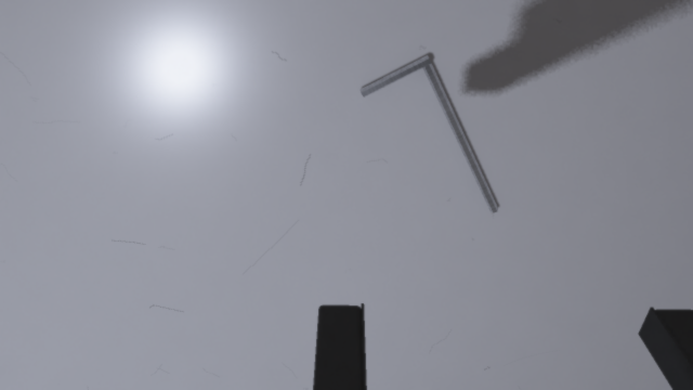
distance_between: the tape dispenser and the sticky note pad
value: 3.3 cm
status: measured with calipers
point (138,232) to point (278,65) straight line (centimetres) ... 10.4
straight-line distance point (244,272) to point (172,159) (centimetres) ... 6.5
